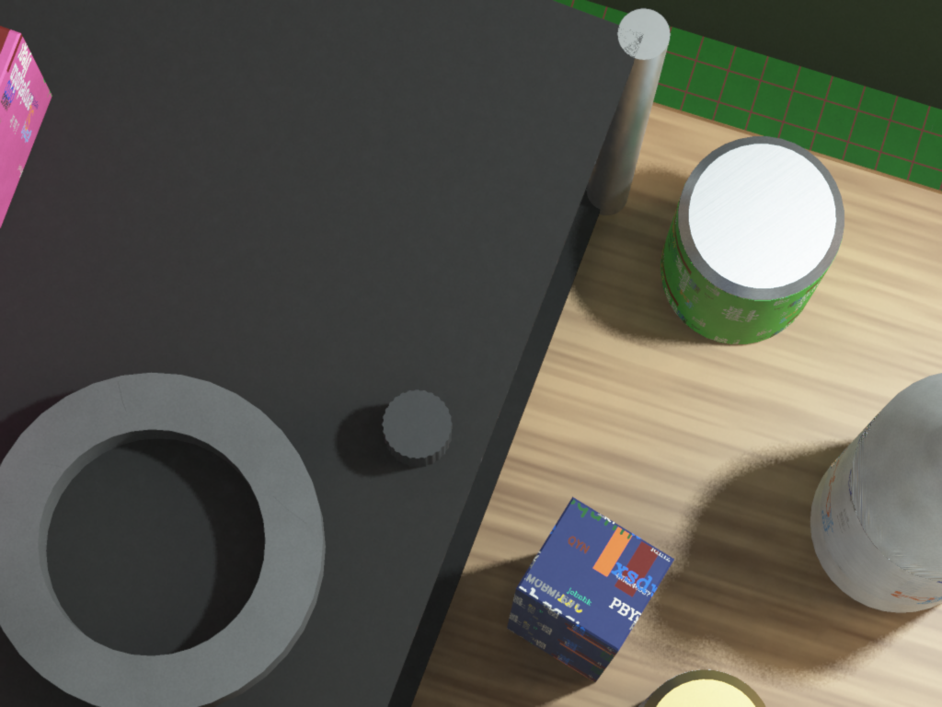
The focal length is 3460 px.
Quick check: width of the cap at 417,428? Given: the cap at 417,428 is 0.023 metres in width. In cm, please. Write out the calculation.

Actual span = 2.3 cm (your figure)
So the width is 2.3 cm.
